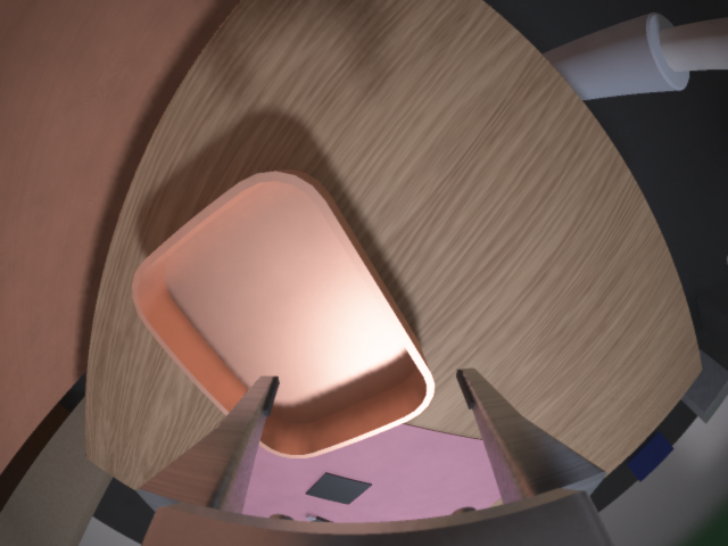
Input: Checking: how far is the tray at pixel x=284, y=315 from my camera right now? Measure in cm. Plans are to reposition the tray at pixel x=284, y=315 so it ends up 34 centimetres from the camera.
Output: about 24 centimetres
